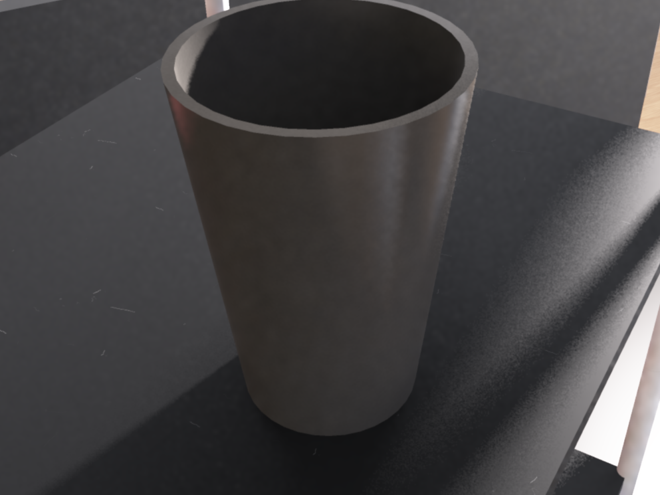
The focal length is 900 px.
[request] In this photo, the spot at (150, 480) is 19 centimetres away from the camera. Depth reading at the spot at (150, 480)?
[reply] 19 centimetres
